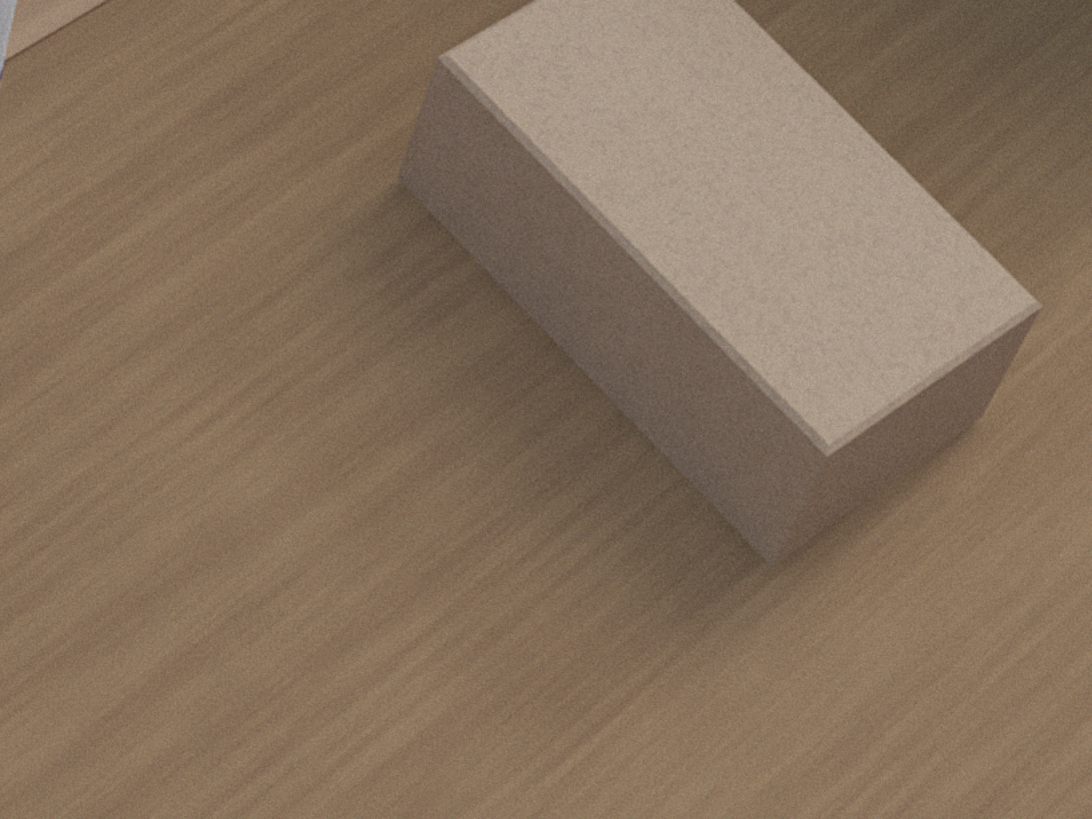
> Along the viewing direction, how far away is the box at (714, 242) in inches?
Approximately 21 in
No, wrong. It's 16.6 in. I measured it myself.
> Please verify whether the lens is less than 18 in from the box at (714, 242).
Yes
